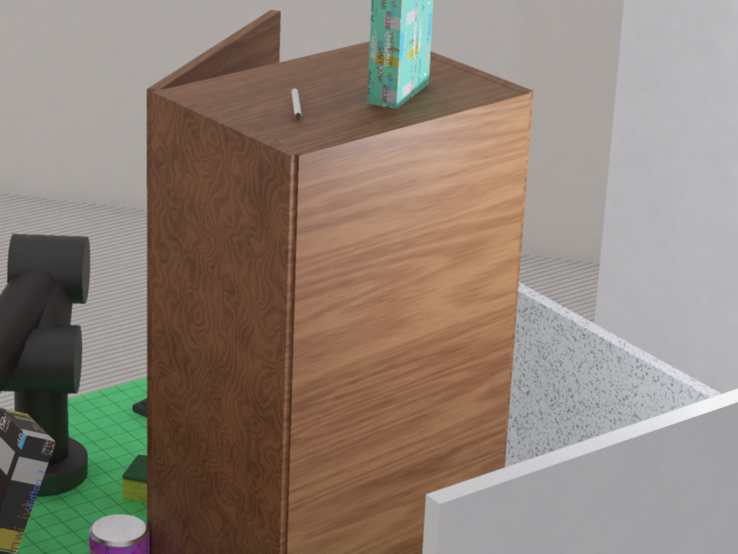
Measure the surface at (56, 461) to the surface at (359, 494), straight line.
Approximately 2ft.
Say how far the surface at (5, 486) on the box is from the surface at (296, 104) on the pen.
Approximately 1.9ft.
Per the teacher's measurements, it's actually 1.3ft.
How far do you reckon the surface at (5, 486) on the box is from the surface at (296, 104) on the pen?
1.3ft.
